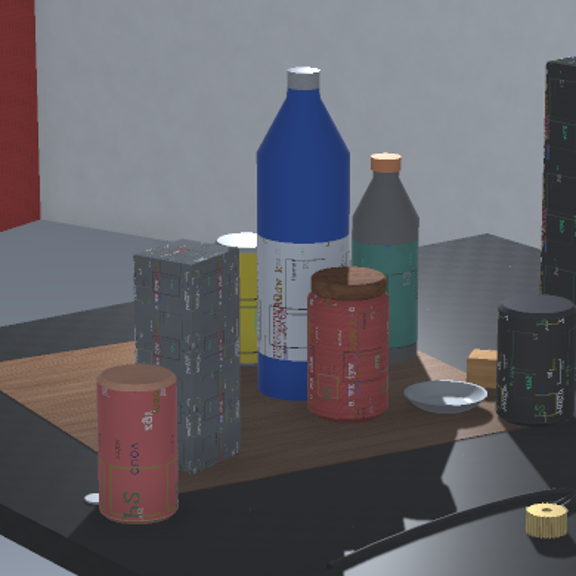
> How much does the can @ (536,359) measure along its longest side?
12 centimeters
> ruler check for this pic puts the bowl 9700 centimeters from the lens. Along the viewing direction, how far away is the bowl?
9700 centimeters can't be right. It looks like about 258 centimeters.
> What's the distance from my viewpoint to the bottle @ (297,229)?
252 centimeters
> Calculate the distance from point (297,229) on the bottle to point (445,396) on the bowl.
22 centimeters
